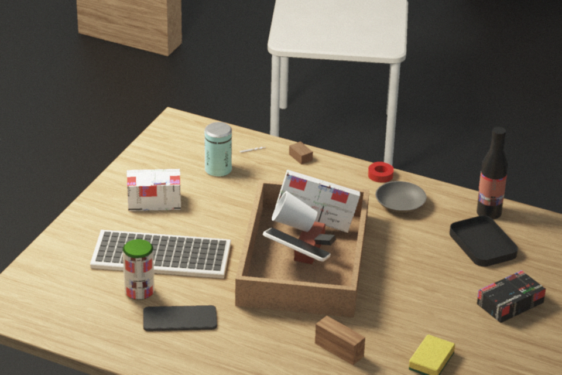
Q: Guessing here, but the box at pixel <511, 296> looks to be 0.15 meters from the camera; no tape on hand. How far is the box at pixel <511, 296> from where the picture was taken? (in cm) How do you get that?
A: Actual size: about 13.8 cm
Endpoints: (483, 309), (538, 283)
Size in pixels = sqrt((538 - 483)^2 + (309 - 283)^2) = 61 px
Focal length: about 1550 px
Distance = focal length * actual size / size in pixels = 1550 * 13.8 / 61 = 350.7 cm
